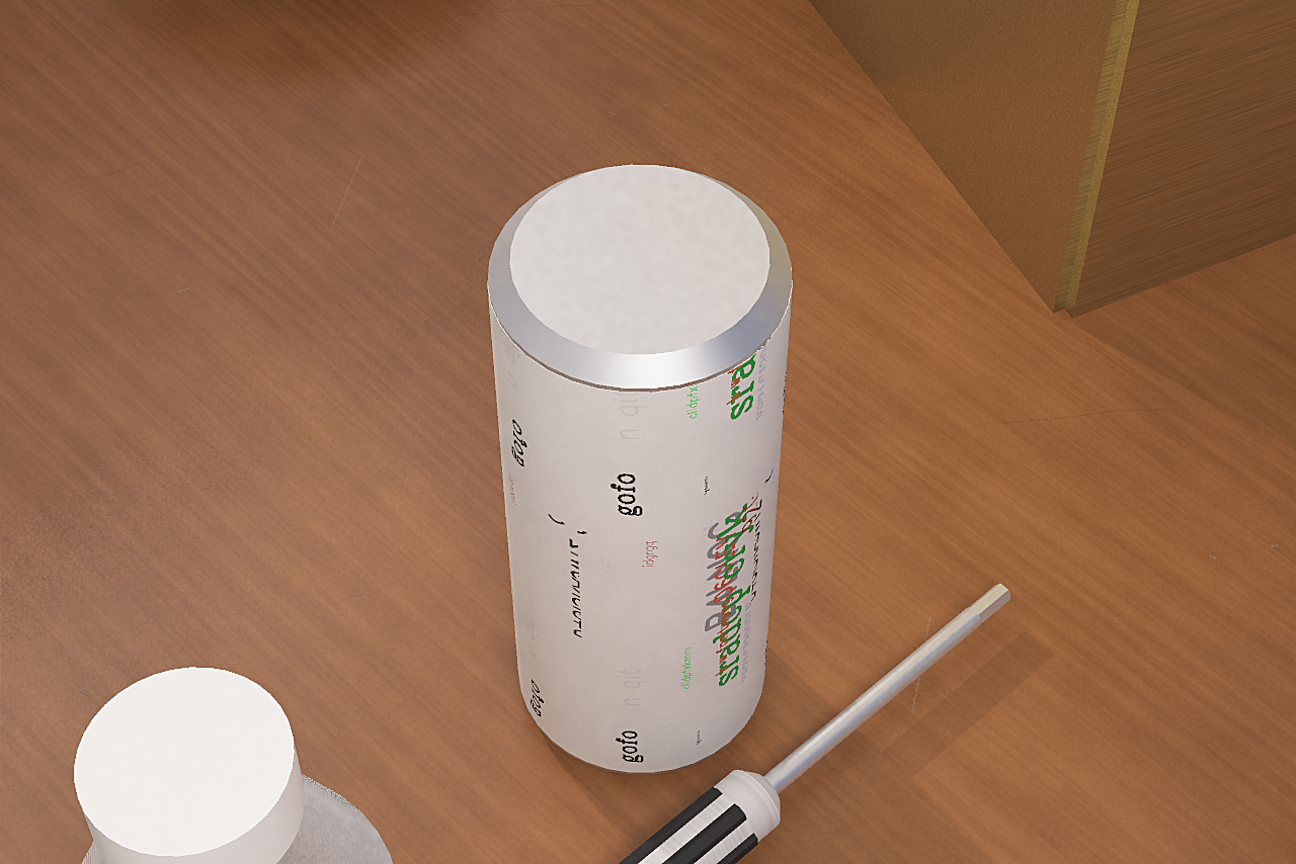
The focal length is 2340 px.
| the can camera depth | 16 inches |
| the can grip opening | 2 inches |
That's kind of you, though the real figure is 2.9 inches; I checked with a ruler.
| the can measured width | 2.9 inches |
